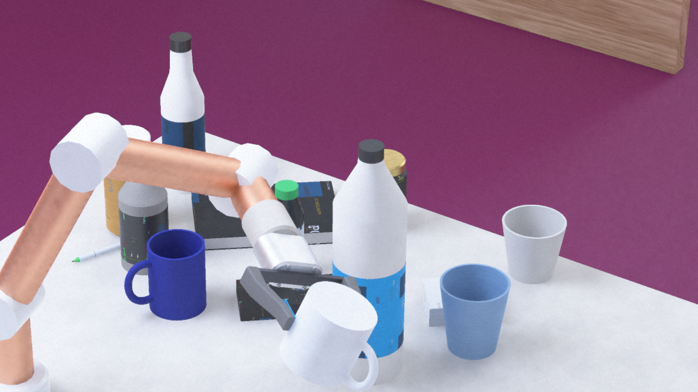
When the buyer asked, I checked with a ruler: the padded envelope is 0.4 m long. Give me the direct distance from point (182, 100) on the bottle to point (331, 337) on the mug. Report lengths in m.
0.7
